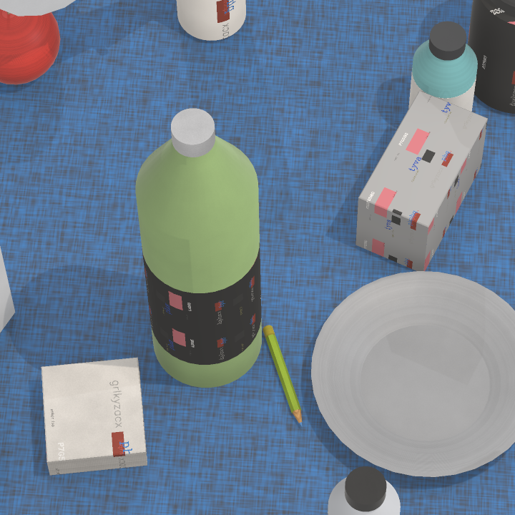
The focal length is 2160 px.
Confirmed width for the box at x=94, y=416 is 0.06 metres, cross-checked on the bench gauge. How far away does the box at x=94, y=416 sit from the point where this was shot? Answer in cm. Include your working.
Physical span ≈ 6.0 cm (as stated)
Edge pixels: (44, 420), (142, 412)
Apparent span = √((142 − 44)² + (420 − 412)²) = 98 px
Depth = focal length × physical span ÷ apparent span = 2160 × 6.0 ÷ 98 = 132.2 cm
